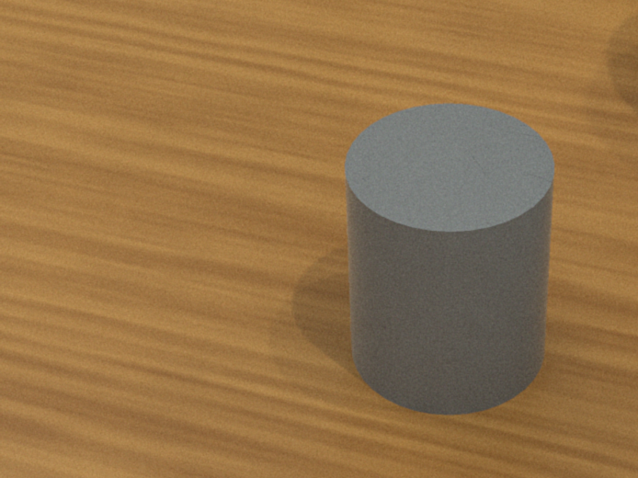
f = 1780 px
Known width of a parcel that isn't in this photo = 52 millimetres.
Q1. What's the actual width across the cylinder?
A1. 56 millimetres

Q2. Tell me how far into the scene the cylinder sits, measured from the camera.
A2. 476 millimetres

